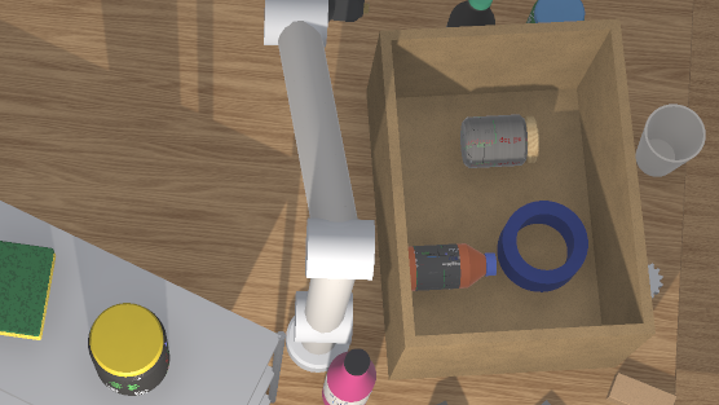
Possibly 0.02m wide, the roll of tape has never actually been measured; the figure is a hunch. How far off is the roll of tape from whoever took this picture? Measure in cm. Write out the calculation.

Physical size ≈ 12.1 cm
Opposite edges: (509, 278), (574, 213)
Size in the image = √((574 - 509)² + (278 - 213)²) = 92 px
Focal length ≈ 1730 px
Distance from the camera = focal length · physical size / size in the image = 1730 · 12.1 / 92 = 227.5 cm
